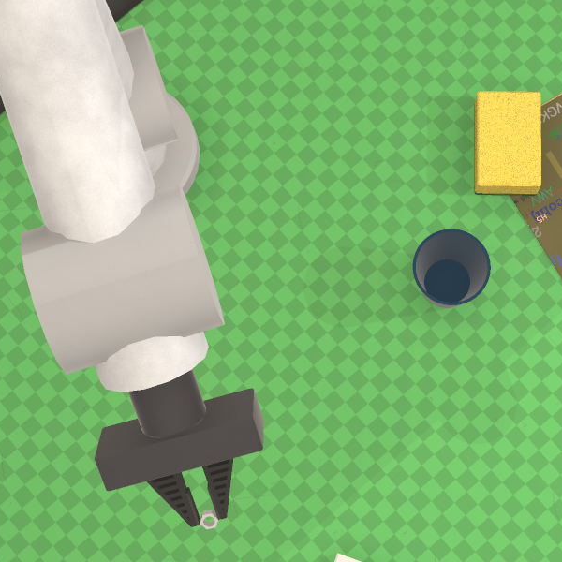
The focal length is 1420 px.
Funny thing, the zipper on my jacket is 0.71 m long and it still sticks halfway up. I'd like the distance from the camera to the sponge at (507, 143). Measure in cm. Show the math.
Physical size ≈ 6.6 cm
Endpoints: (474, 143), (540, 143)
Size in pixels = 540 - 474 = 66 px
Distance from the camera = focal length × physical size / size in pixels = 1420 × 6.6 / 66 = 142.0 cm
